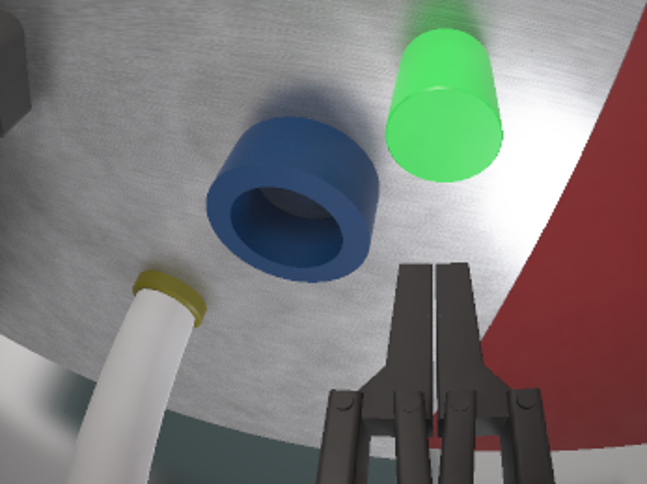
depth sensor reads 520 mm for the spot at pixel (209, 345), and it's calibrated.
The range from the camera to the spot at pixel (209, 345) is 520 mm.
